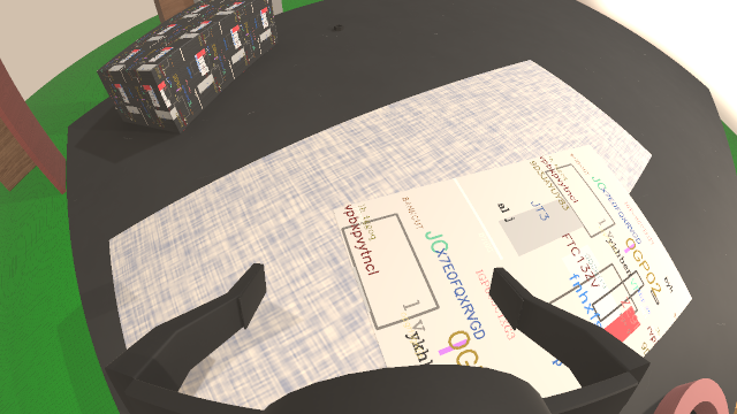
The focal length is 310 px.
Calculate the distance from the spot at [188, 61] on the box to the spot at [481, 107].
32.1 cm
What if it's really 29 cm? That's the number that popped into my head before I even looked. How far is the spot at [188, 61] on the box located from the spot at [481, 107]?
32.1 cm
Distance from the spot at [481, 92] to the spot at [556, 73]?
18.1 cm
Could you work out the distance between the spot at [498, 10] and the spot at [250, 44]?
52.8 cm
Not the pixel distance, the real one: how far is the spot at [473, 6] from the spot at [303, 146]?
54.8 cm
